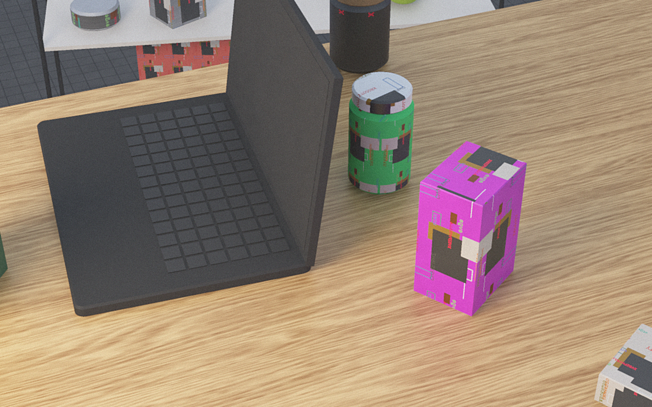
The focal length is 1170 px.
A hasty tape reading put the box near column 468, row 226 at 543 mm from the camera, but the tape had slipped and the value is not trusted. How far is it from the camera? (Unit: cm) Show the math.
True span: about 14.2 cm
Opposite edges: (456, 309), (477, 145)
Apparent span = sqrt((477 - 456)^2 + (309 - 145)^2) = 165 px
Distance from the camera = focal length * true span / apparent span = 1170 * 14.2 / 165 = 100.7 cm
